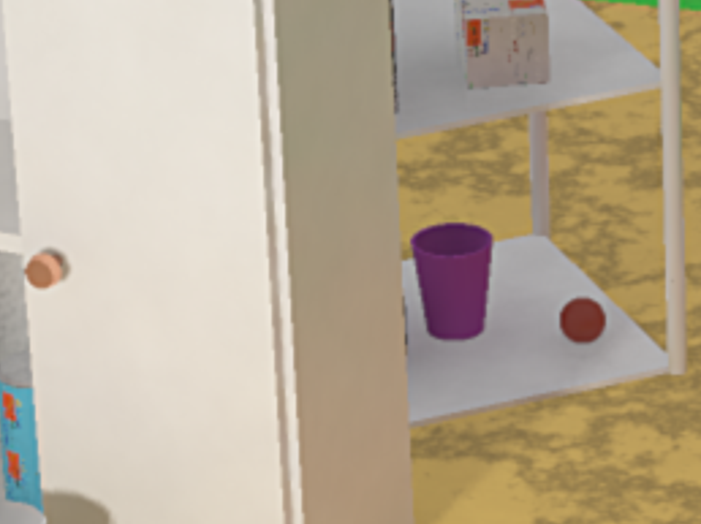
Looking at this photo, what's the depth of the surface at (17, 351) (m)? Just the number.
4.33
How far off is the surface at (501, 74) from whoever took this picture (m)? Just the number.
4.36
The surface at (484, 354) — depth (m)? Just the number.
4.5
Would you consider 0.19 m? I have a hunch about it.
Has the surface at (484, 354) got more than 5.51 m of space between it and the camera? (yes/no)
No
